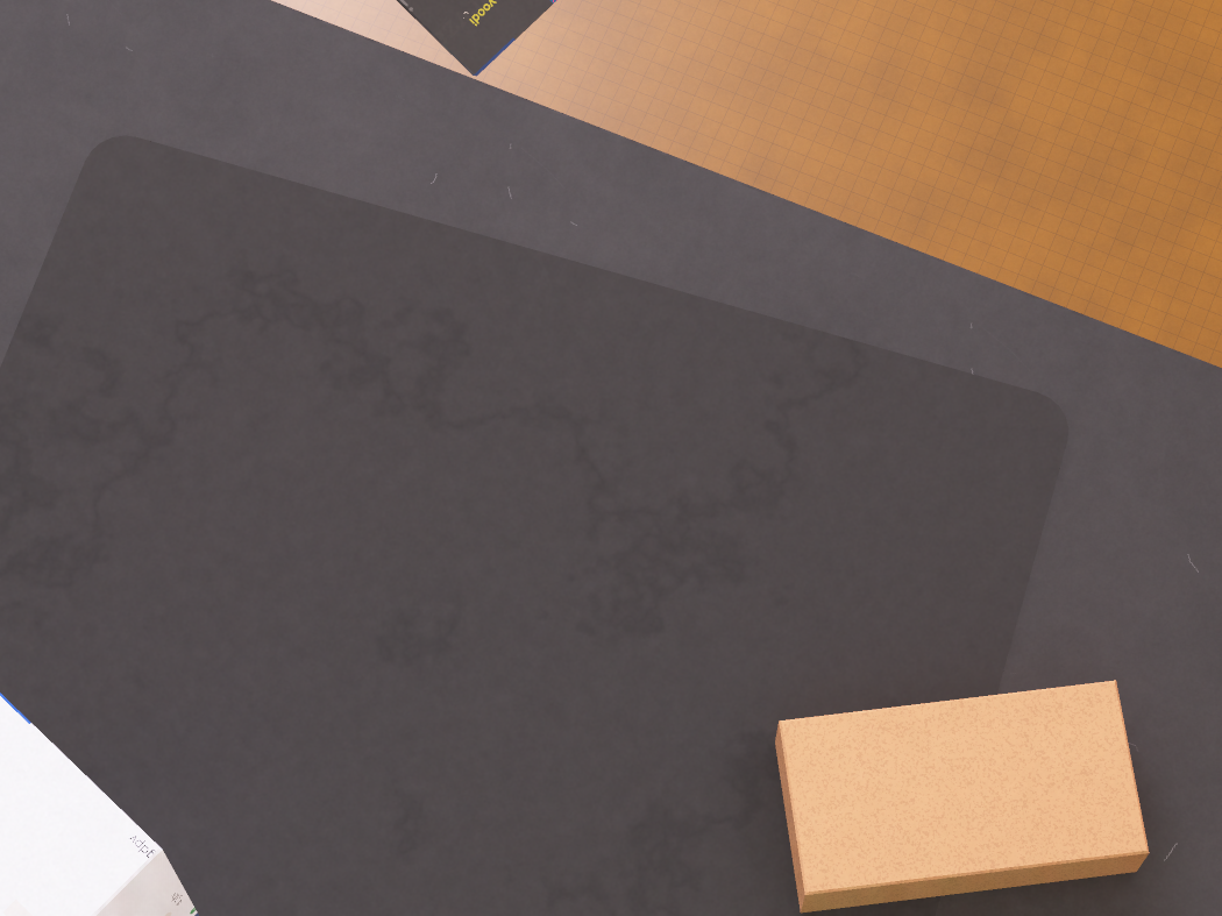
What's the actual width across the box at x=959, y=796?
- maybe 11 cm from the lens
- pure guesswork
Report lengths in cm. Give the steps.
Distance from the camera ≈ 107.2 cm
Opposite edges: (950, 701), (973, 890)
Apparent size = √((973 − 950)² + (890 − 701)²) = 190 px
Focal length ≈ 3140 px
Actual size = distance from the camera × apparent size / focal length = 107.2 × 190 / 3140 = 6.5 cm
